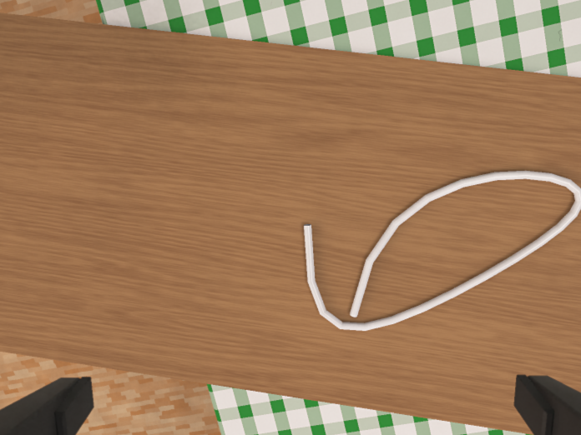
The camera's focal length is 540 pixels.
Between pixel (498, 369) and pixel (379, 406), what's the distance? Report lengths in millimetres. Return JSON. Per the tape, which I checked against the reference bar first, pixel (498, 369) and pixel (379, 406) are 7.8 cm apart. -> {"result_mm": 78}
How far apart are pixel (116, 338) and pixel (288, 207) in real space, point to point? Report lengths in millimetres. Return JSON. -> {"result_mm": 145}
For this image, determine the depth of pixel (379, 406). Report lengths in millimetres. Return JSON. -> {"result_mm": 349}
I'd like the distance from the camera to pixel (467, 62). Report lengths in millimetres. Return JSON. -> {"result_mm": 301}
